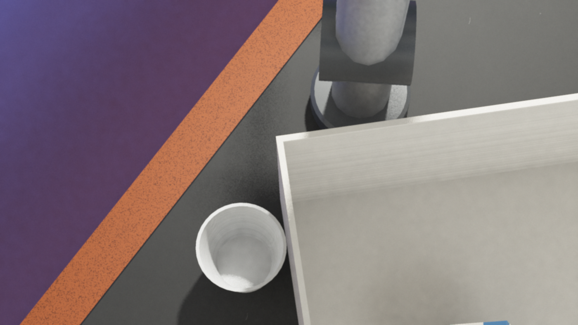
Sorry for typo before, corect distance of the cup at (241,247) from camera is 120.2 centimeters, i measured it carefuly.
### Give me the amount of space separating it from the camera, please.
120.2 centimeters.

